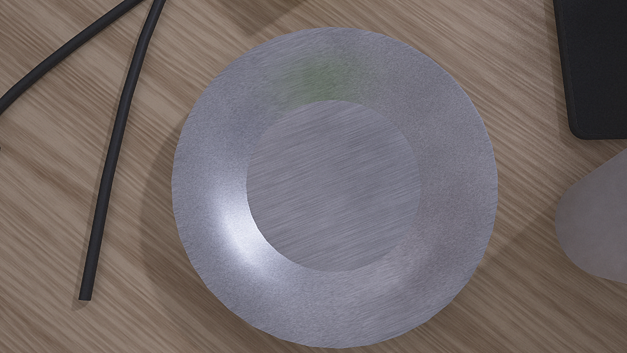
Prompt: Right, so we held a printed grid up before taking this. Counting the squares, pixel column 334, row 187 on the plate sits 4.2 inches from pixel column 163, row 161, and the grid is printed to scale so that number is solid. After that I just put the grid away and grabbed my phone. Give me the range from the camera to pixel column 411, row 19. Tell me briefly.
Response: 12.8 inches from the camera.

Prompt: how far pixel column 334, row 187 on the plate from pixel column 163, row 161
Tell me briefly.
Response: 4.2 inches

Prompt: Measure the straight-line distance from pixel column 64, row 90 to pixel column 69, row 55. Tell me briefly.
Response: 0.9 inches

